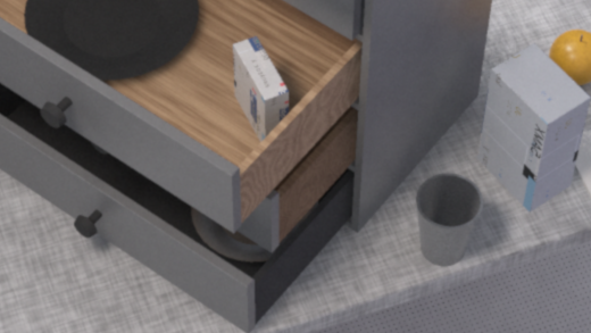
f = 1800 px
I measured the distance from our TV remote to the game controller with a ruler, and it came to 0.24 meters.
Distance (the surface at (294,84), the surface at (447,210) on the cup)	0.3 meters.
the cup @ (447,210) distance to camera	2 meters.
